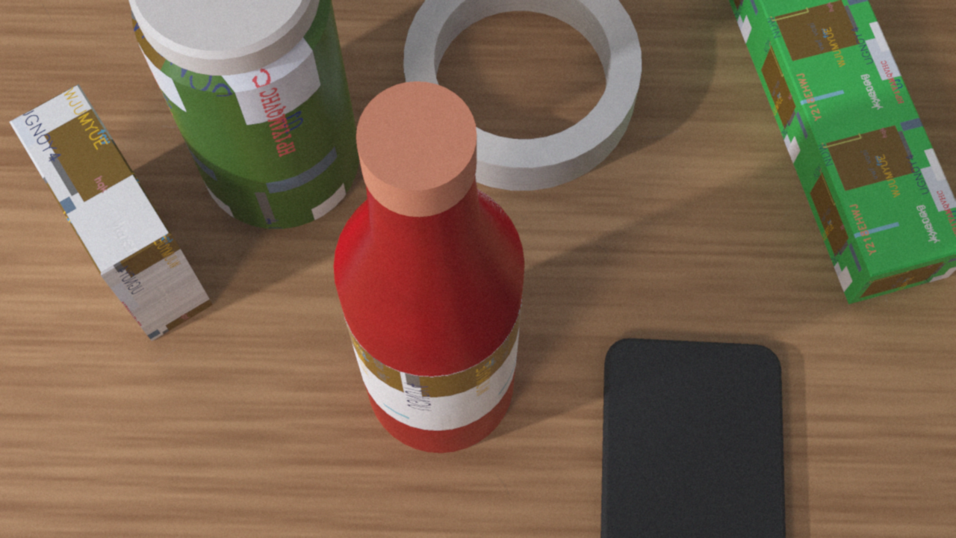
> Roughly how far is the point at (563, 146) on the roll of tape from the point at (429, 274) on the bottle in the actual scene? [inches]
That's roughly 7.6 inches.
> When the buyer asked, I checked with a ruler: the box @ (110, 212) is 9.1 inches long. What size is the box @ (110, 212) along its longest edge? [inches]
From what you told me, 9.1 inches.
